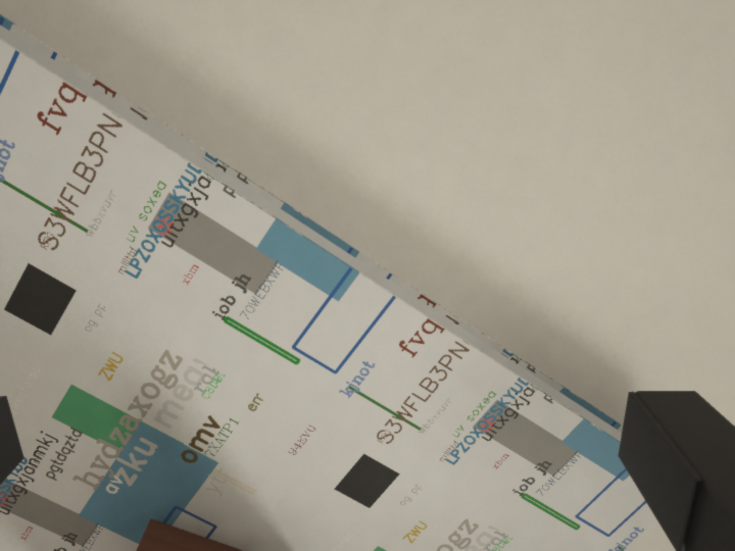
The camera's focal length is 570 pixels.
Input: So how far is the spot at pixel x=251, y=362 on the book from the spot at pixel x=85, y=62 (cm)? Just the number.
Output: 6.8
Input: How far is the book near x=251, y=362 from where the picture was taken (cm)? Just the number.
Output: 11.9
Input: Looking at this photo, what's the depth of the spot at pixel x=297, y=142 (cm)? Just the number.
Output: 11.6
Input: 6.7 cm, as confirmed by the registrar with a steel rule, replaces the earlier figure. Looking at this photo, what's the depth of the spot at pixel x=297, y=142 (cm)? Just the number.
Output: 6.7
